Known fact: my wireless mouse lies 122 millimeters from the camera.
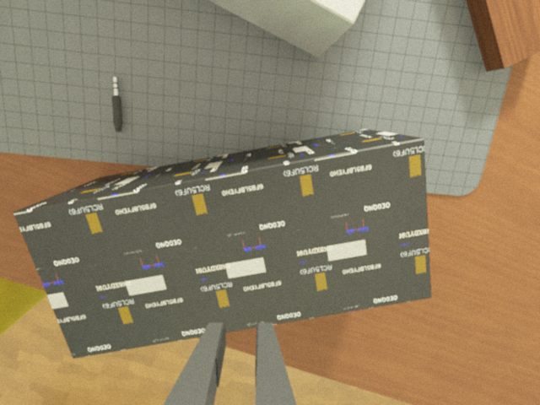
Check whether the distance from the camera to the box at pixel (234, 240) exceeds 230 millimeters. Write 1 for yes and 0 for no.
0
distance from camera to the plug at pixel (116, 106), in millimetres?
245 millimeters
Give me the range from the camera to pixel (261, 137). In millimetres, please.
261 millimeters
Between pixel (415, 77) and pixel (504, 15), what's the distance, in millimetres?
64 millimeters
